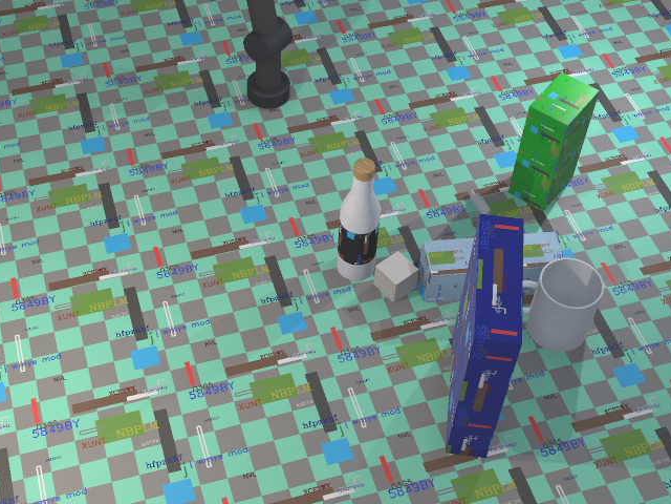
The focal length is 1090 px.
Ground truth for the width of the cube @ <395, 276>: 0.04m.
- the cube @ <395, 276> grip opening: 0.04m
